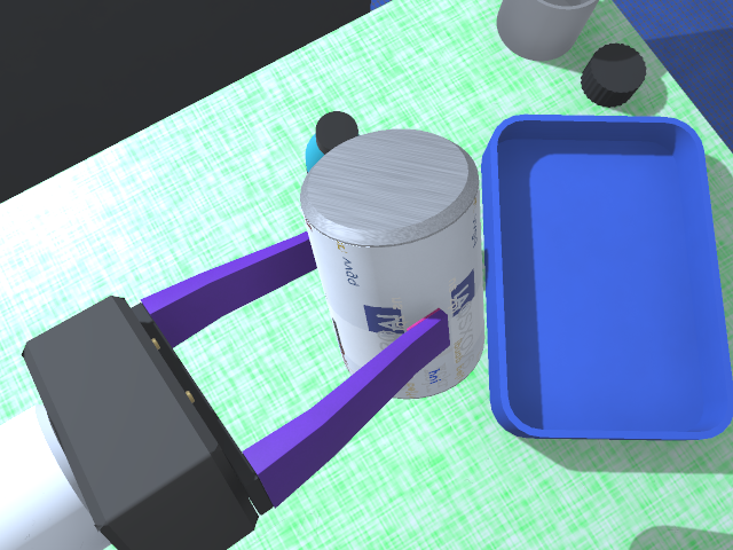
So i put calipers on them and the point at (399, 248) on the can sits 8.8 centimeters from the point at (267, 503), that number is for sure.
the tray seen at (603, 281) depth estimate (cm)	49.4
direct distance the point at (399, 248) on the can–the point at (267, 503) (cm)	8.8
